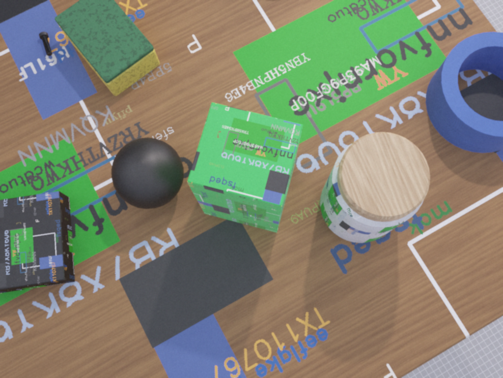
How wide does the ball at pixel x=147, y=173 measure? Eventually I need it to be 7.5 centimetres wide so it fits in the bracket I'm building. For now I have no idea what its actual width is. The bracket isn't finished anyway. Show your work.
Depth ≈ 46.9 cm
Opposite edges: (122, 198), (172, 148)
Apparent size = √((172 − 122)² + (198 − 148)²) = 71 px
Focal length ≈ 520 px
True size = depth × apparent size / focal length = 46.9 × 71 / 520 = 6.4 cm
